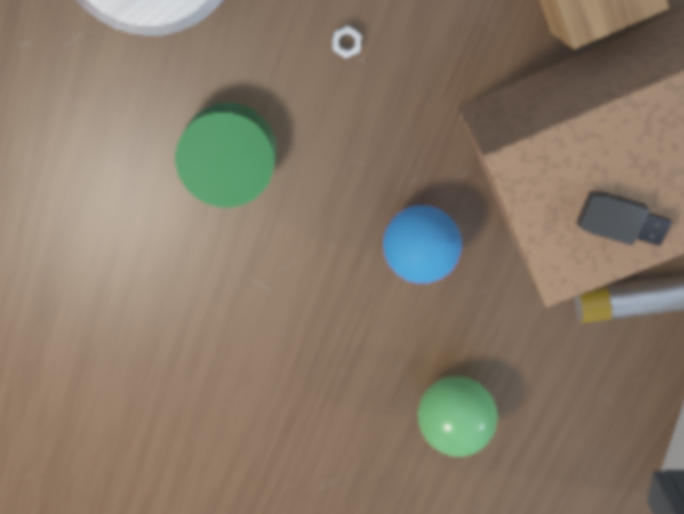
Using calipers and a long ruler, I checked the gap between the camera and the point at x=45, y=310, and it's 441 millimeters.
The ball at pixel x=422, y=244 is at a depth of 391 millimeters.
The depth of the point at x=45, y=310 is 441 millimeters.
